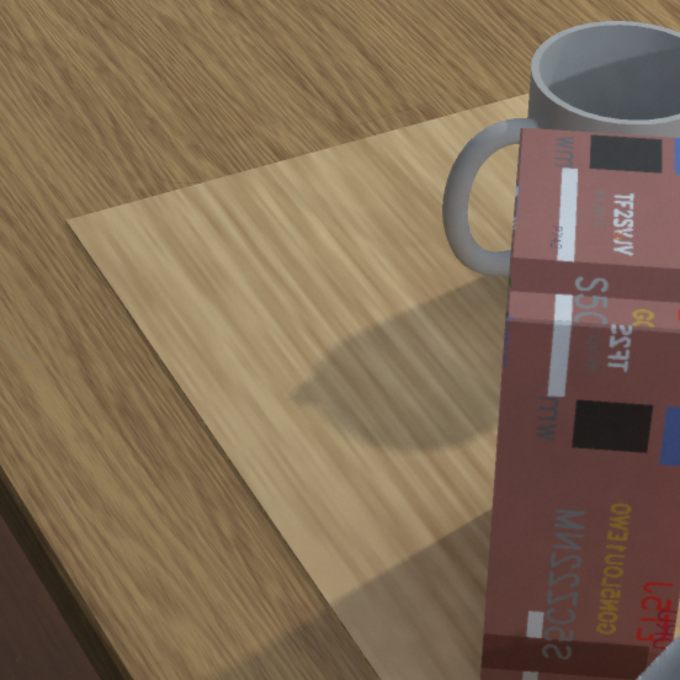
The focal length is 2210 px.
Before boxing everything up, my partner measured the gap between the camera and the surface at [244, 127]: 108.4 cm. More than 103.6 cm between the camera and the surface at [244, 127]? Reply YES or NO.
YES
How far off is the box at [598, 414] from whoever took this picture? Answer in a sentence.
That's 69.9 cm.
